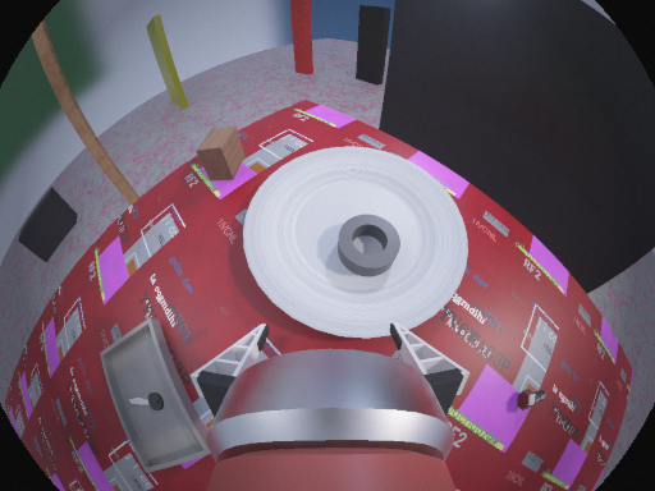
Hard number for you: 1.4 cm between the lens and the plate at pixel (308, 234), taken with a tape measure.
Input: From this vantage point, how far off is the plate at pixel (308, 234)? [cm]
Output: I think there's been a mix-up: it looks like 22.3 cm, not 1.4 cm.
